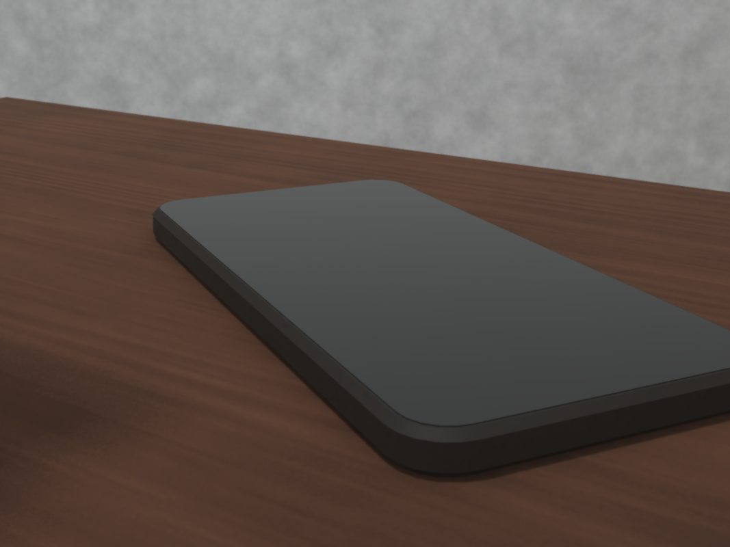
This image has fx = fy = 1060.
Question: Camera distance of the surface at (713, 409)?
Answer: around 17.5 cm

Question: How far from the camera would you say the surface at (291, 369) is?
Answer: around 19.6 cm

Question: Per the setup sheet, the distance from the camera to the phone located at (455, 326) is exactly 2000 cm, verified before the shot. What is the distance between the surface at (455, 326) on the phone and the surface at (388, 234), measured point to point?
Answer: around 6.2 cm

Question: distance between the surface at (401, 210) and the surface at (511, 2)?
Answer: around 197.8 cm

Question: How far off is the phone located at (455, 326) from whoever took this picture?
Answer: About 19.5 cm, going by the photo. Is 2000 cm a typo?

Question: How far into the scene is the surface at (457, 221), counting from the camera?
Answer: around 26.4 cm

